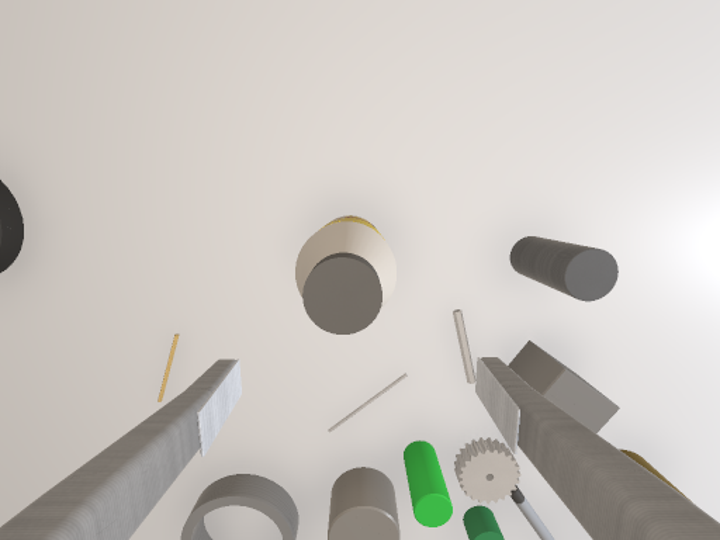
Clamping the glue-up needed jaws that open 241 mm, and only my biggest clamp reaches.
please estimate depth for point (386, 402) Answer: roughly 296 mm
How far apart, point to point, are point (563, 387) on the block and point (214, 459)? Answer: roughly 282 mm
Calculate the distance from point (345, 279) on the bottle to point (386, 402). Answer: roughly 198 mm
